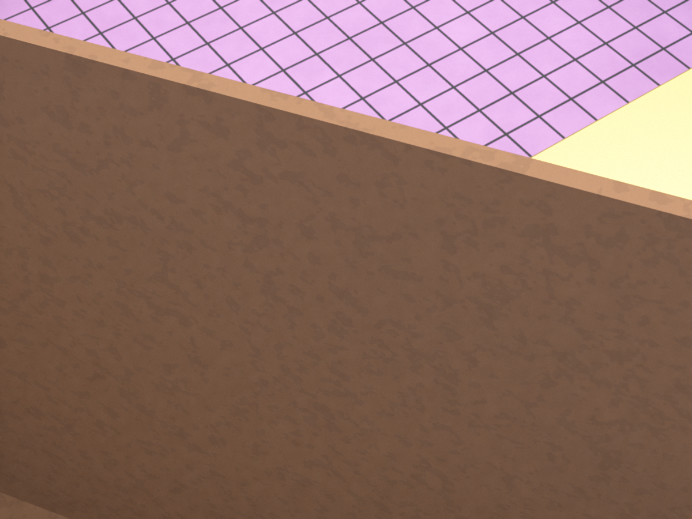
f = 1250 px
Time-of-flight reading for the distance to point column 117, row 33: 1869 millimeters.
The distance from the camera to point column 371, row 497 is 355 millimeters.
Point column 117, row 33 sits 1869 millimeters from the camera.
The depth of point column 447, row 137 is 240 millimeters.
